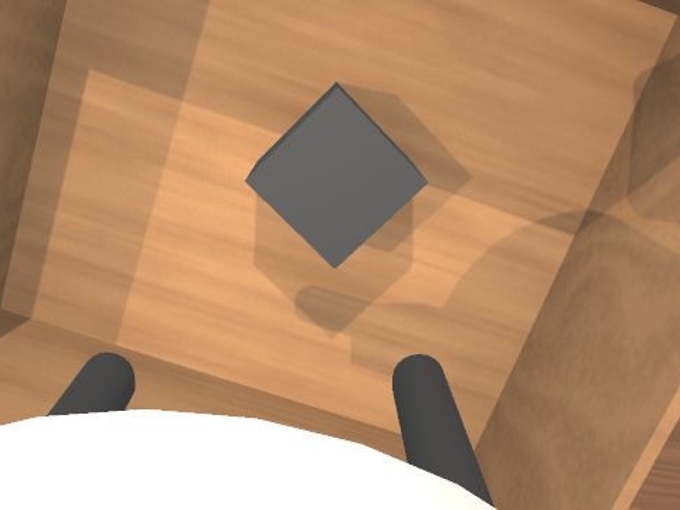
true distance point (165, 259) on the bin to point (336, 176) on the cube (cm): 7
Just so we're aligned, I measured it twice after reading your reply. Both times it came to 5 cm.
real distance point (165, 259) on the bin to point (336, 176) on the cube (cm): 5
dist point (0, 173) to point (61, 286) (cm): 3
